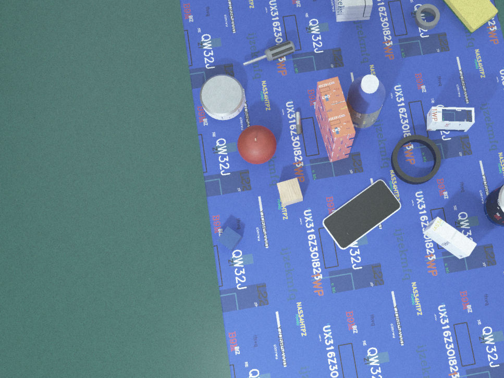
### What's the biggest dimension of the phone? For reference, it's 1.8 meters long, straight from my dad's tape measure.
It looks closer to 0.14 meters, so I'd double-check that 1.8 meters.

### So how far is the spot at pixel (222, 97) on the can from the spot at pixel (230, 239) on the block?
Roughly 0.27 meters

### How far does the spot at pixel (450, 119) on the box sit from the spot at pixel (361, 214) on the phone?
Roughly 0.25 meters

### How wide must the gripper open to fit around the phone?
Roughly 0.07 meters

